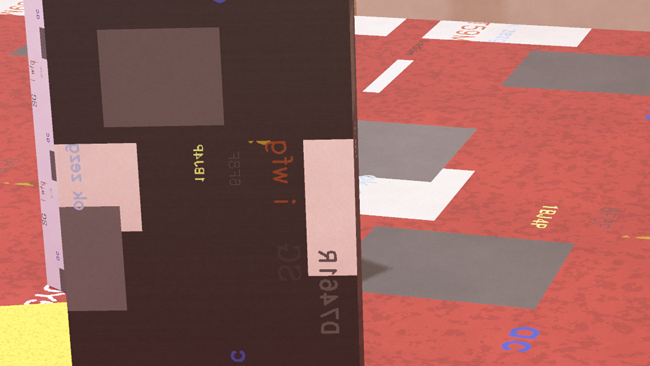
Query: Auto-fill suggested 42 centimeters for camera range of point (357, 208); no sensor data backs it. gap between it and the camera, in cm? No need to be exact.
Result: 58 centimeters
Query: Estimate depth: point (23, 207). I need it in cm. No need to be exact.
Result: 91 centimeters
